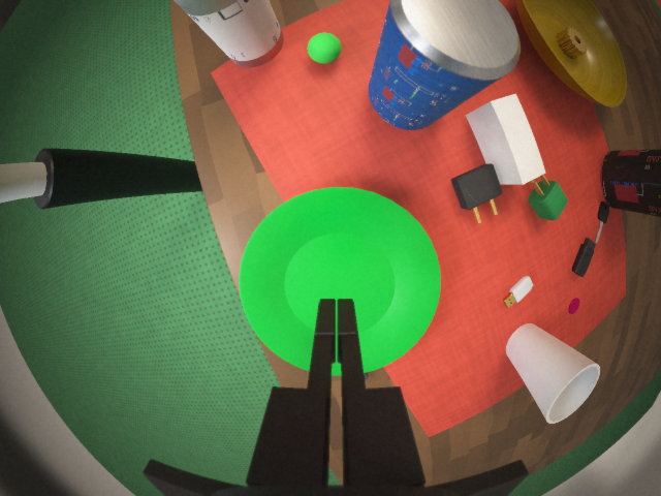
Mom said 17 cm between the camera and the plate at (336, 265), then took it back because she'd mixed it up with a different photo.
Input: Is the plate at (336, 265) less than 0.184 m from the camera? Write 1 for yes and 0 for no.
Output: 0
